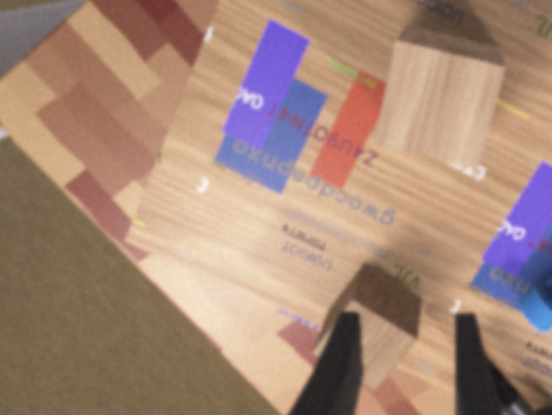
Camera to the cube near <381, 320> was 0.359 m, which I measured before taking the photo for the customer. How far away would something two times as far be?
0.718 m
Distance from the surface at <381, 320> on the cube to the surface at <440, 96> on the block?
0.135 m
